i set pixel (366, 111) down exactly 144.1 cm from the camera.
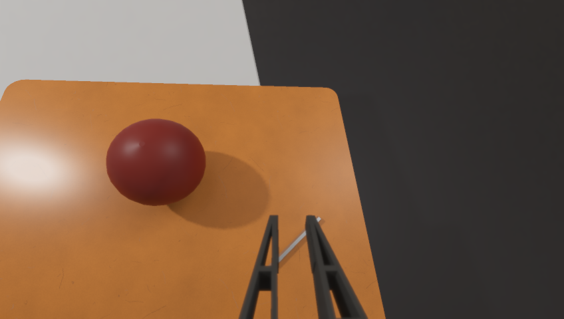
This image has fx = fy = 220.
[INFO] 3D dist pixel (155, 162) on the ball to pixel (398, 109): 161.2 cm
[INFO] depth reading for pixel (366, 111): 144.1 cm
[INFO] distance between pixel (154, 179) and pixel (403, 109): 164.6 cm
